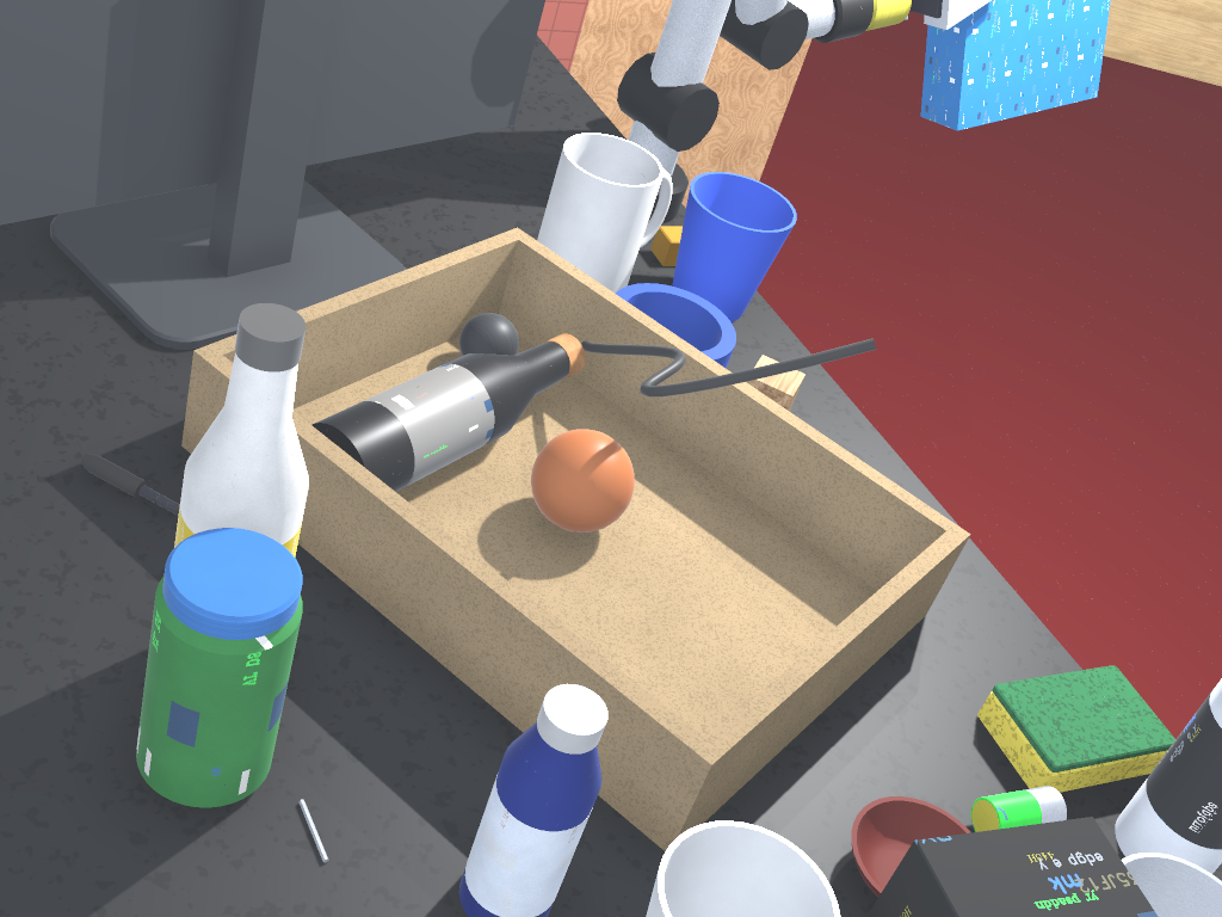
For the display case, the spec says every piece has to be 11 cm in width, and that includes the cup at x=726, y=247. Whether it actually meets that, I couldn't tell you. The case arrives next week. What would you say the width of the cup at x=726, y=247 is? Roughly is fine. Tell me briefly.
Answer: The width of the cup at x=726, y=247 is 8 cm.
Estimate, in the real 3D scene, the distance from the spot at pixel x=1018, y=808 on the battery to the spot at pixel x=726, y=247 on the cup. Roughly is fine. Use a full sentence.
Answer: From the spot at pixel x=1018, y=808 on the battery to the spot at pixel x=726, y=247 on the cup it is 51 cm.
